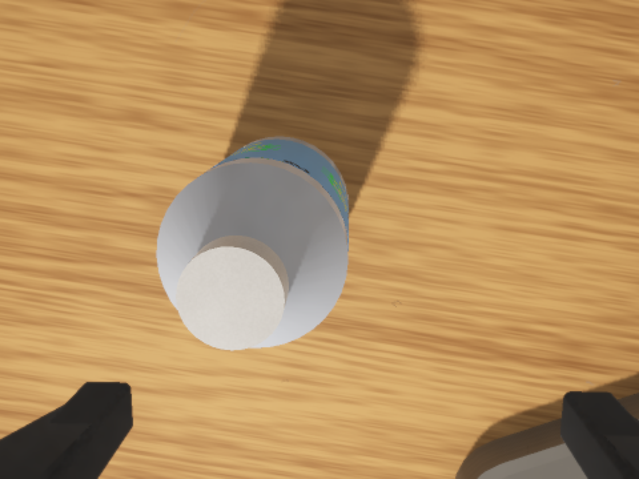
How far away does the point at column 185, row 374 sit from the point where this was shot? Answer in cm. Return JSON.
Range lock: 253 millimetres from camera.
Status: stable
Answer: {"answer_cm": 25.3}
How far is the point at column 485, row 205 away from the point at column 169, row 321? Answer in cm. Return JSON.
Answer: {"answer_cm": 12.3}
